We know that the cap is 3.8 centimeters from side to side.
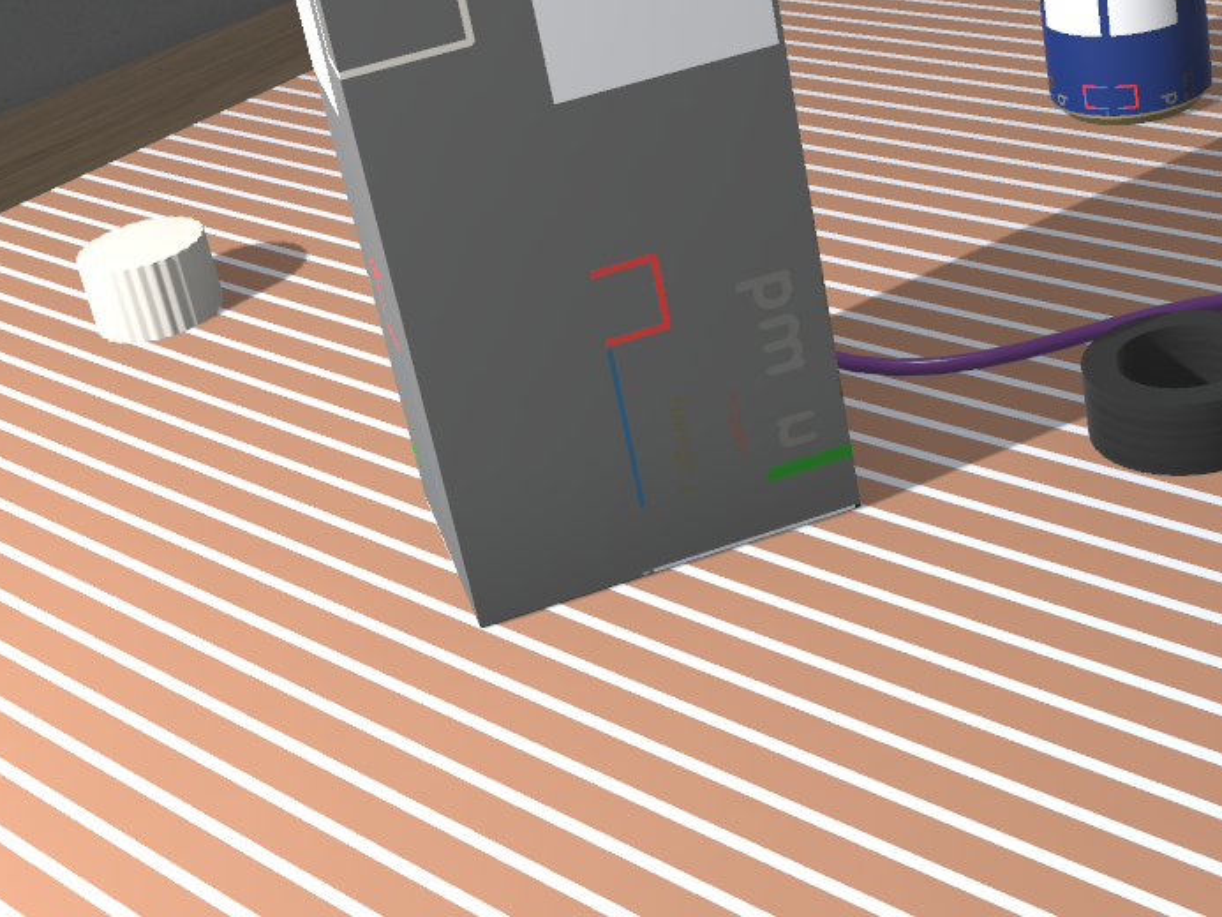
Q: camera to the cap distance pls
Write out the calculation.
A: Actual size = 3.8 cm (as stated)
Endpoints: (89, 298), (212, 261)
Size in the image = sqrt((212 - 89)^2 + (298 - 261)^2) = 128 px
Focal length ≈ 2190 px
Depth = focal length * actual size / size in the image = 2190 * 3.8 / 128 = 65.0 cm
